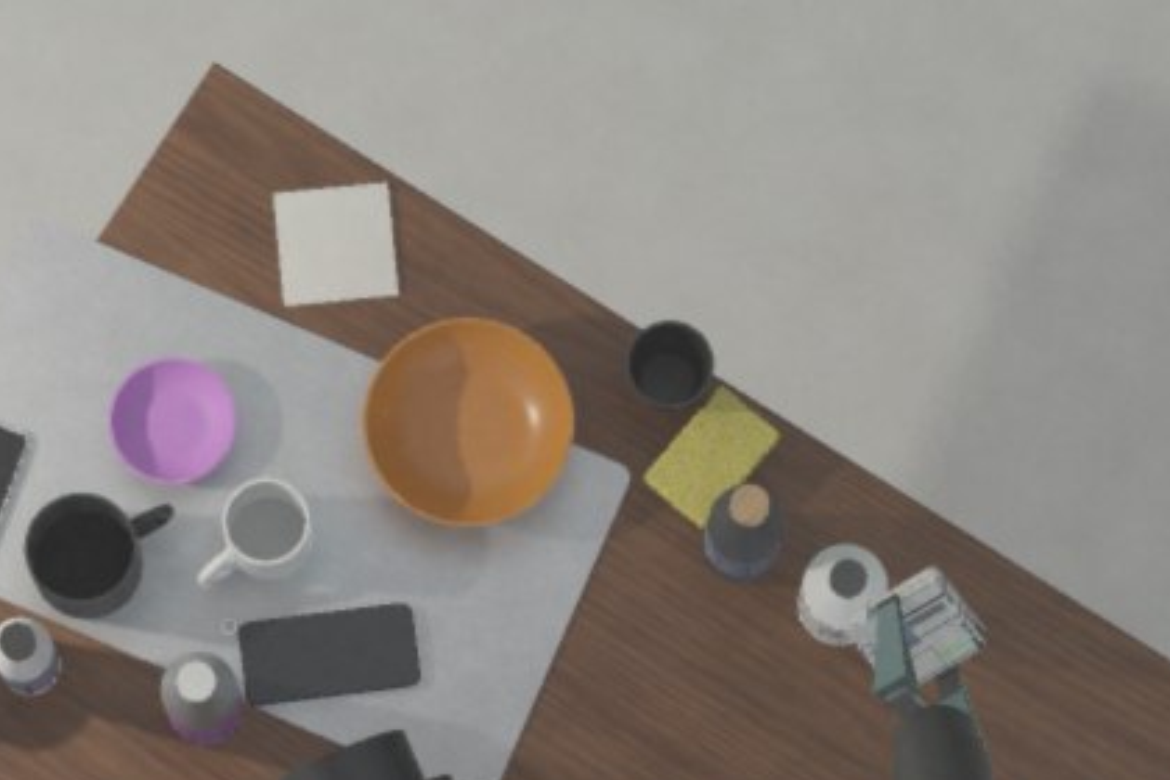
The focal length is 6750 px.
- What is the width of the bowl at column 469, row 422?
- Approximately 17 cm.
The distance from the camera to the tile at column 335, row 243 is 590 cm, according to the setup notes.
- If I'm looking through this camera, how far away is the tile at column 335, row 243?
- 590 cm.
